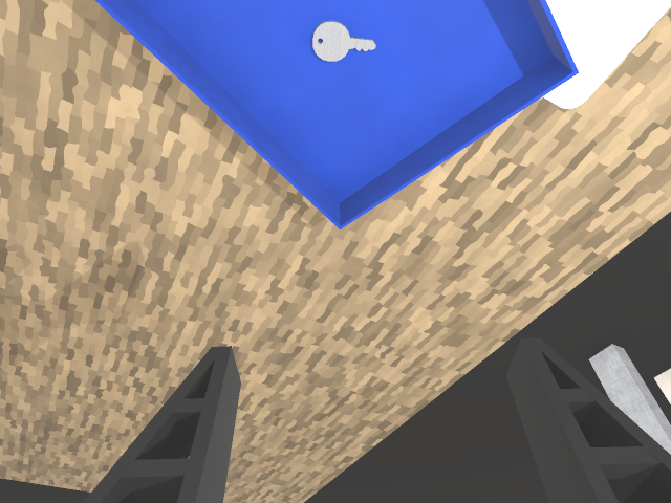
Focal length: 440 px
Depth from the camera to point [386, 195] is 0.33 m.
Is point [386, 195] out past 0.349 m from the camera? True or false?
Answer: false
